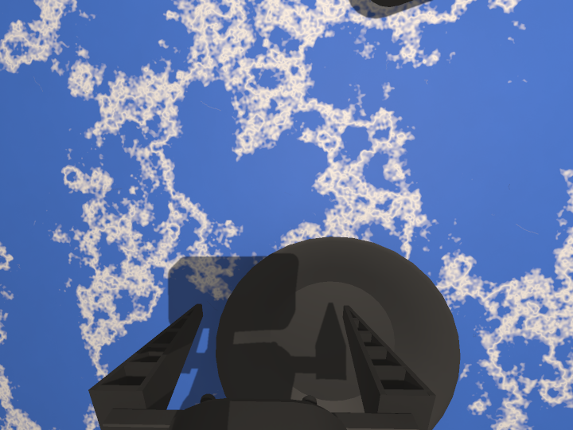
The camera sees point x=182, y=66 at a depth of 18.3 centimeters.
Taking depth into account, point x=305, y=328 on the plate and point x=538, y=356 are 16.7 centimeters apart.
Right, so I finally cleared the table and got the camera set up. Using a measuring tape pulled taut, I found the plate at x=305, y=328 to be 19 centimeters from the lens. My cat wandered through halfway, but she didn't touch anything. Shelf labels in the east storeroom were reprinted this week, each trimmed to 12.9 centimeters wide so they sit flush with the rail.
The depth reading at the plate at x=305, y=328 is 19 centimeters.
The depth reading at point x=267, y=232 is 19.1 centimeters.
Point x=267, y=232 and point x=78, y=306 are 16.8 centimeters apart.
